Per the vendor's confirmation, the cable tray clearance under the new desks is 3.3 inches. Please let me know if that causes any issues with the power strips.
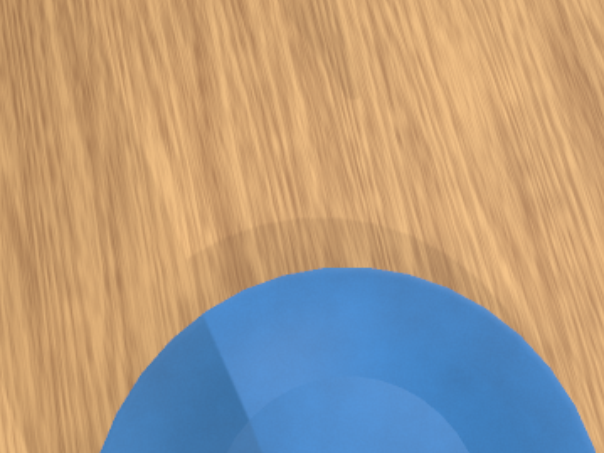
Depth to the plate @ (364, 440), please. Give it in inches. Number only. 10.7
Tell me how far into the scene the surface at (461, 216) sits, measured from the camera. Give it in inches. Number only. 11.7
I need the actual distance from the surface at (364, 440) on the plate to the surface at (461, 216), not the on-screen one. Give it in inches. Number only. 4
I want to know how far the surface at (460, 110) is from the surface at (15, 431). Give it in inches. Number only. 8.9
